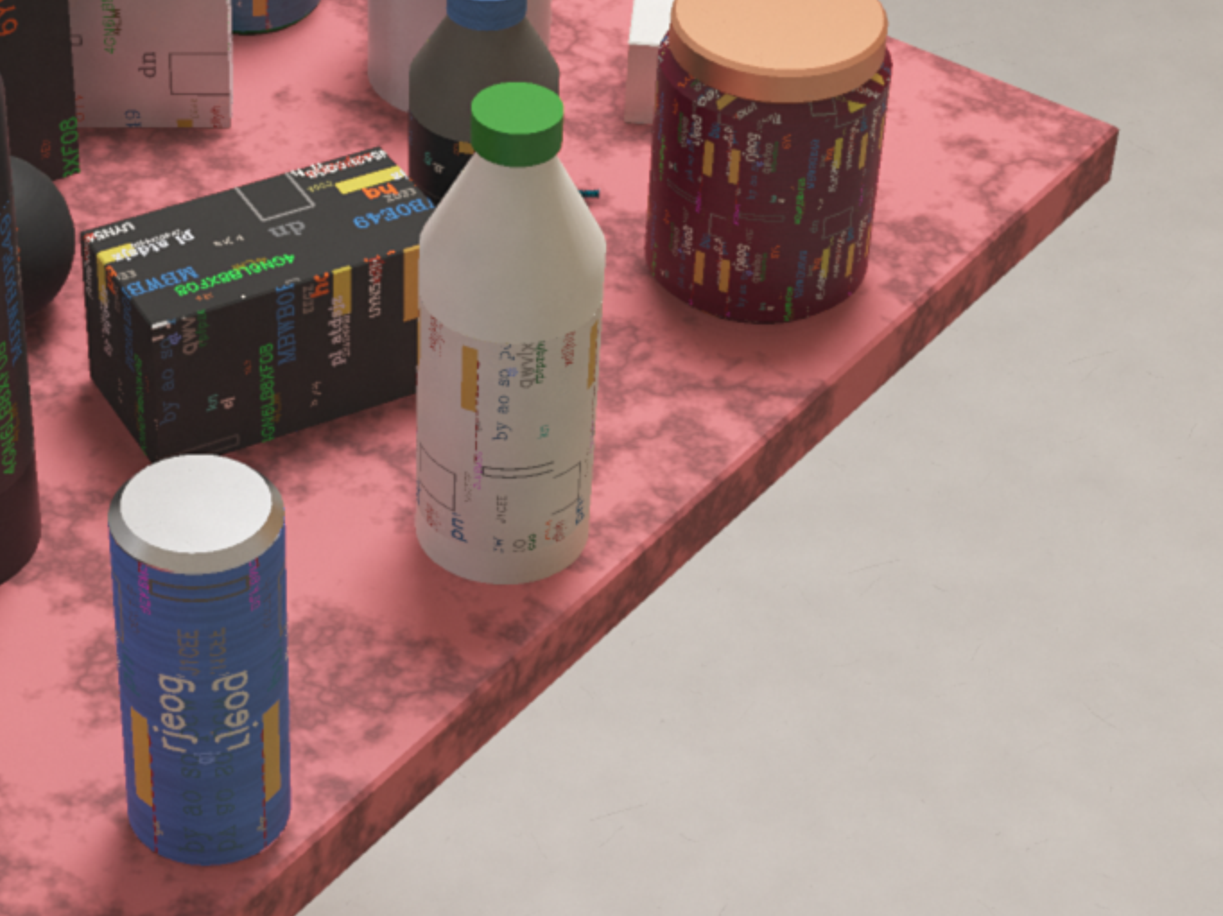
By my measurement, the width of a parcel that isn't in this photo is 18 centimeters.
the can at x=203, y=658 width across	5 centimeters
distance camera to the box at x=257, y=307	115 centimeters
